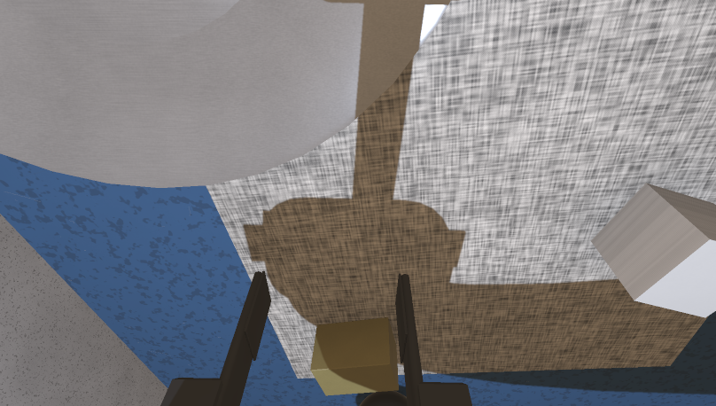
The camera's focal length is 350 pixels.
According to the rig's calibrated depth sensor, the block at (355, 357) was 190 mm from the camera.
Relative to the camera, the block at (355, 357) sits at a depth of 190 mm.
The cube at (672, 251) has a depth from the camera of 128 mm.
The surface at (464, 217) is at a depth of 159 mm.
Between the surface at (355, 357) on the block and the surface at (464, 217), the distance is 98 mm.
